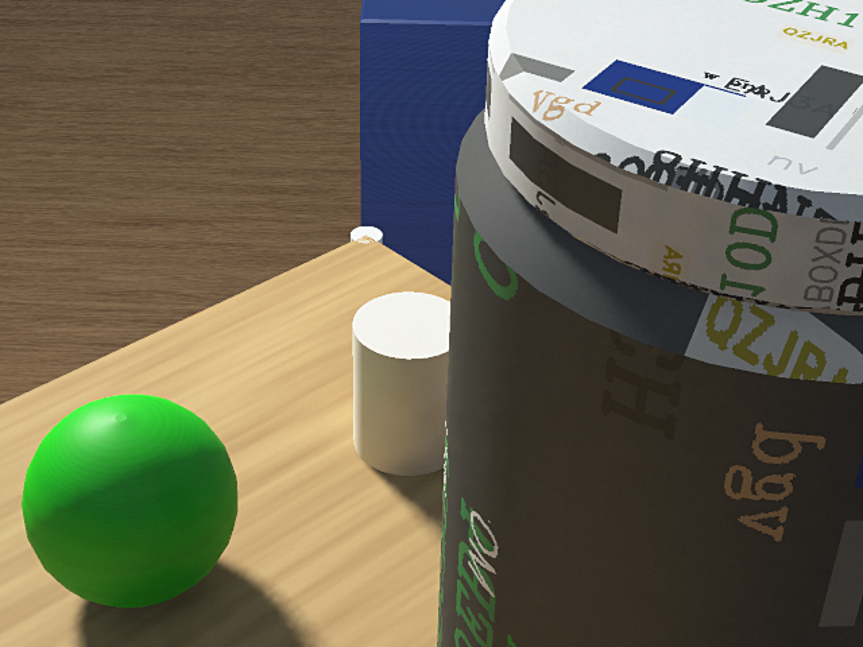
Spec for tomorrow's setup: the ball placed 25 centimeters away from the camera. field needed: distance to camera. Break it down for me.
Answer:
Actual size: about 3.8 cm
Endpoints: (34, 548), (227, 452)
Size in the image = sqrt((227 - 34)^2 + (548 - 452)^2) = 216 px
Focal length: about 1480 px
Distance = focal length * actual size / size in the image = 1480 * 3.8 / 216 = 26.0 cm
